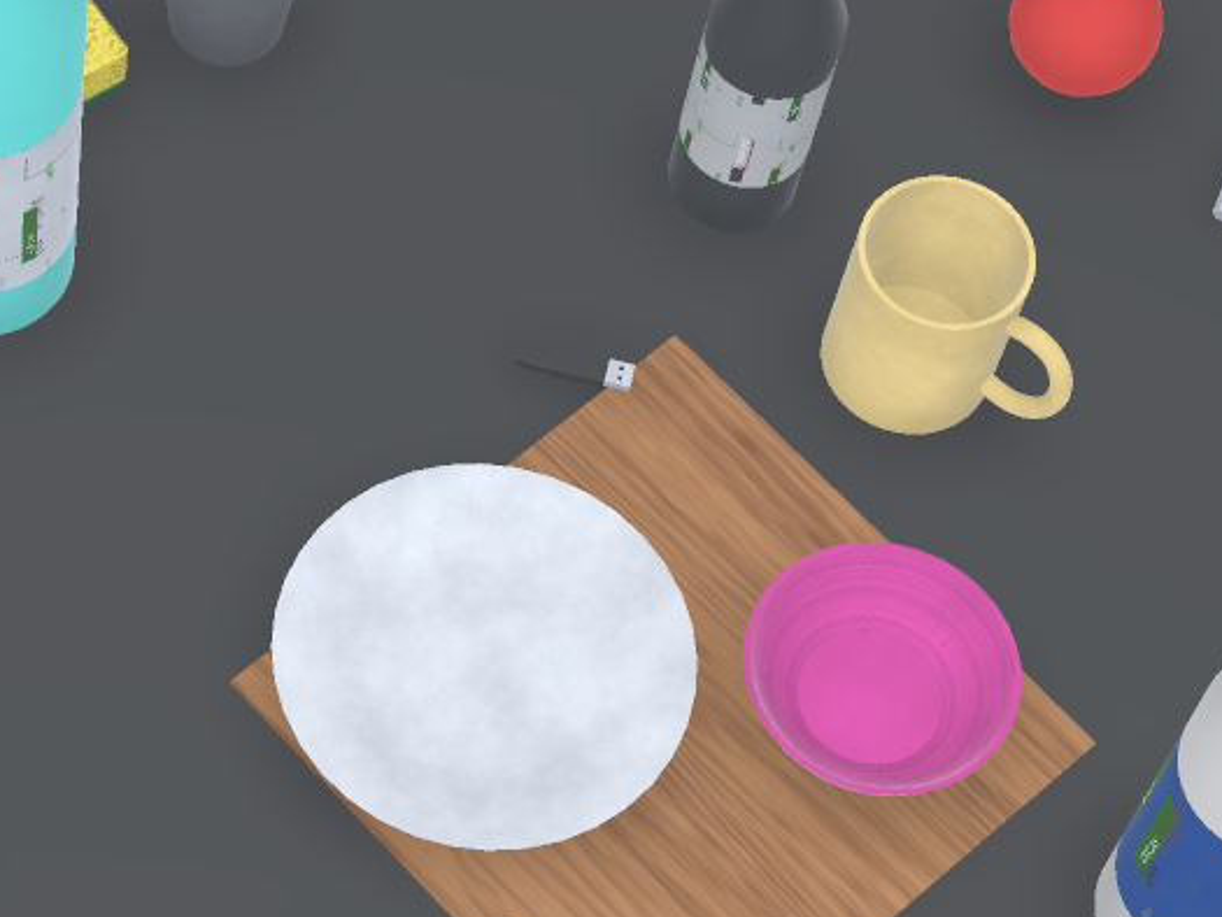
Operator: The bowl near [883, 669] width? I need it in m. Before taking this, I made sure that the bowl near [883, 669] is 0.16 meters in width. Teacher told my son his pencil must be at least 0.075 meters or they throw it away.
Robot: 0.16
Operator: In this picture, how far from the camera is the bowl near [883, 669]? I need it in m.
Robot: 2.72
